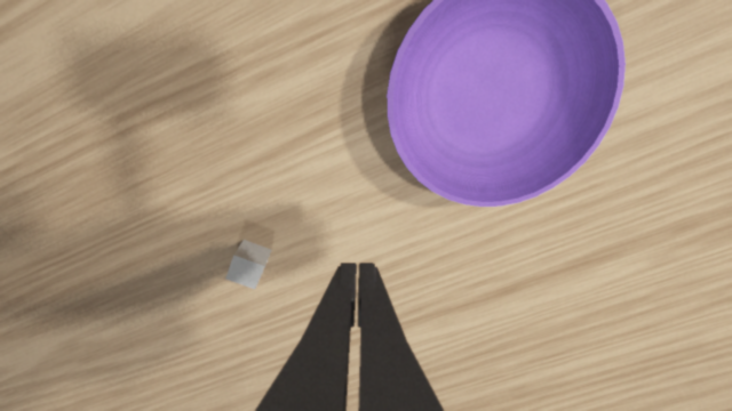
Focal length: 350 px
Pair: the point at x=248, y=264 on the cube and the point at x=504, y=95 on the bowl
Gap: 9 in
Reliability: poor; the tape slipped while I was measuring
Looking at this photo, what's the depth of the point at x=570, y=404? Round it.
It's roughly 13 in from the lens.

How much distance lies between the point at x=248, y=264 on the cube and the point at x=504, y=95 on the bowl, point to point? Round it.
Straight line: 8 in.

